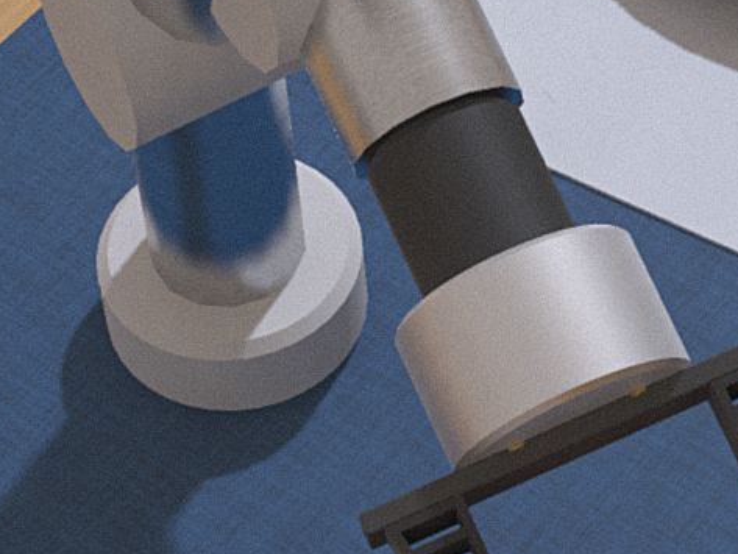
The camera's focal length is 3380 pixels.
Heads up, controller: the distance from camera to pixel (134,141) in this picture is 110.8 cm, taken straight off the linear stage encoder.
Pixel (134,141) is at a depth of 110.8 cm.
